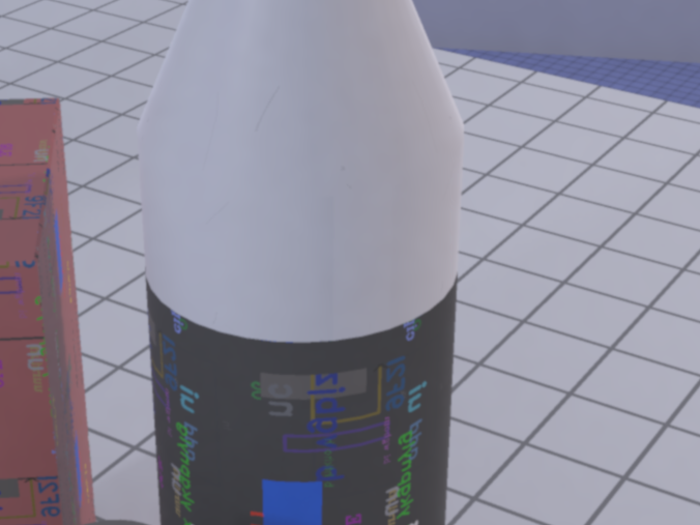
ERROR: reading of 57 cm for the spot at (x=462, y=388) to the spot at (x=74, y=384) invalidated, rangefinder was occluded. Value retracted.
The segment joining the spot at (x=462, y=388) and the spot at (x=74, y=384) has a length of 19.8 cm.
